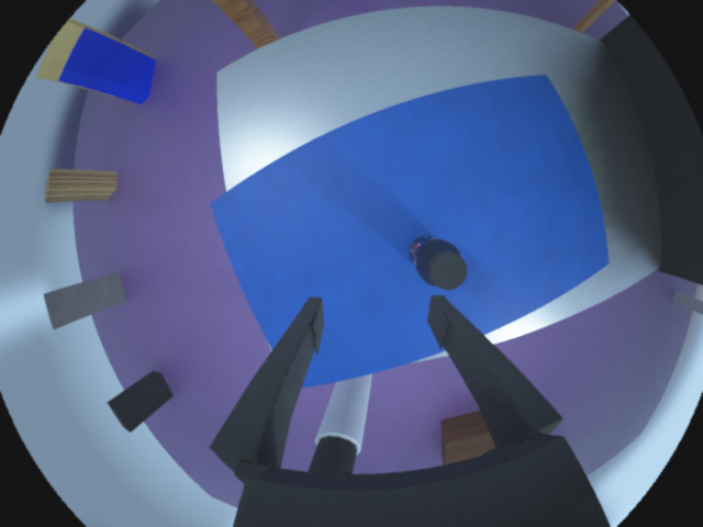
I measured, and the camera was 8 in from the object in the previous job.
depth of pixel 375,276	12 in
